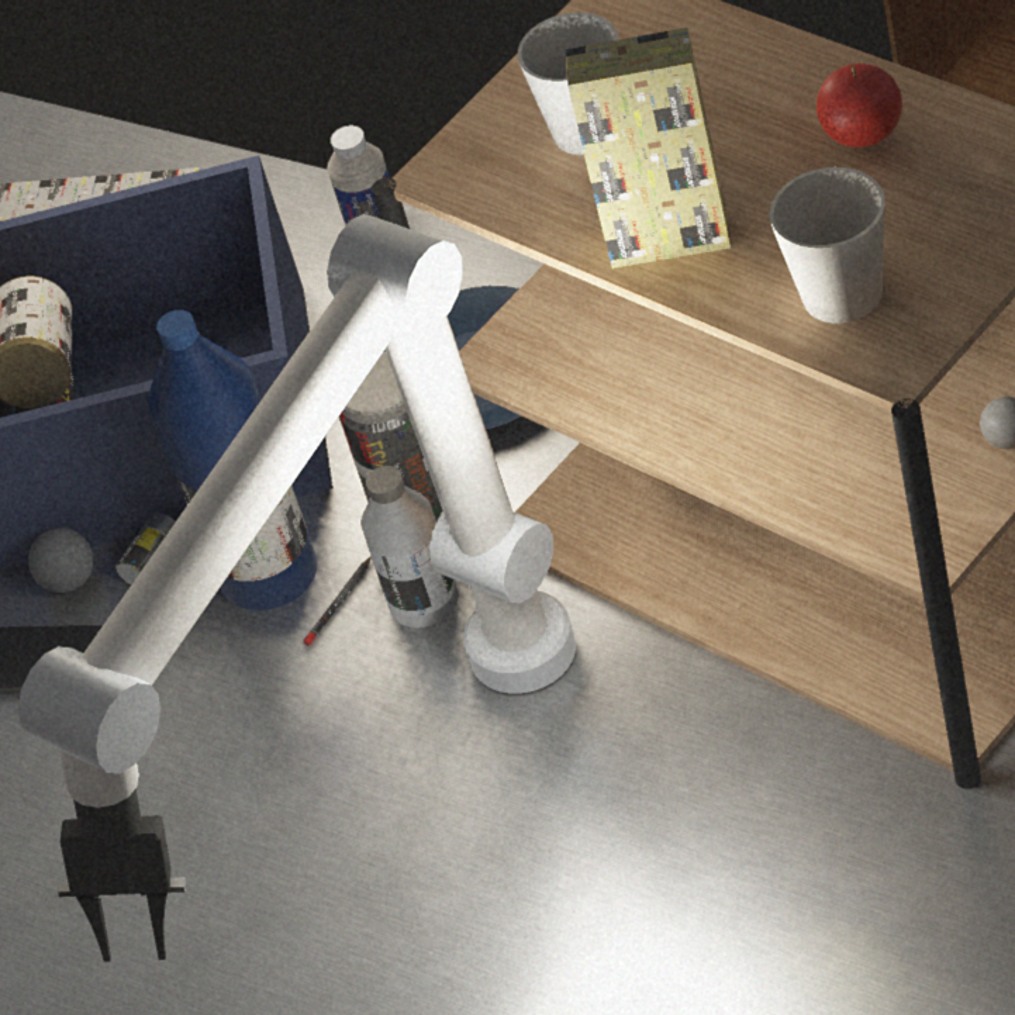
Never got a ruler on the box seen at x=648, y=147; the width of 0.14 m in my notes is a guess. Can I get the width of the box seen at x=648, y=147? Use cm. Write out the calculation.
Distance ≈ 254.9 cm
Edge pixels: (586, 161), (710, 135)
Apparent size = sqrt((710 - 586)^2 + (161 - 135)^2) = 127 px
Focal length ≈ 3600 px
Real size = distance * apparent size / focal length = 254.9 * 127 / 3600 = 9.0 cm
